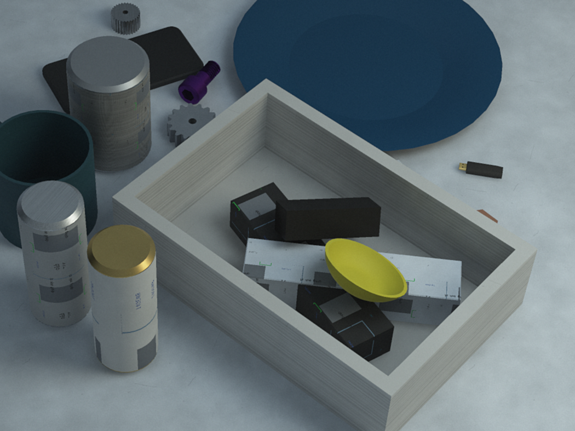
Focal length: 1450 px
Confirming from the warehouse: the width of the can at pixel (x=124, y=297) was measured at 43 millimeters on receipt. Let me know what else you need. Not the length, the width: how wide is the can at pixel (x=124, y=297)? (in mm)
43 millimeters

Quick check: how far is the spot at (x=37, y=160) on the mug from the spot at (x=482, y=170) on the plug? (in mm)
about 344 millimeters

